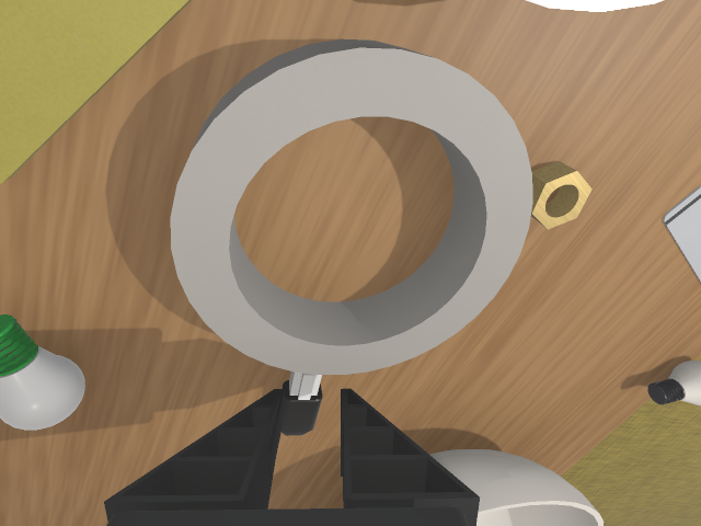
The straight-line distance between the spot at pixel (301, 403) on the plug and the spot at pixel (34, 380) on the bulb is 9.2 cm.
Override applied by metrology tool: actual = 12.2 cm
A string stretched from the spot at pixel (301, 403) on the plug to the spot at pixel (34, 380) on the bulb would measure 12.2 cm.
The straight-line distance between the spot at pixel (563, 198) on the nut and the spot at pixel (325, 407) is 18 cm.
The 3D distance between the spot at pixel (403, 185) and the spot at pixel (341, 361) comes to 8.5 cm.
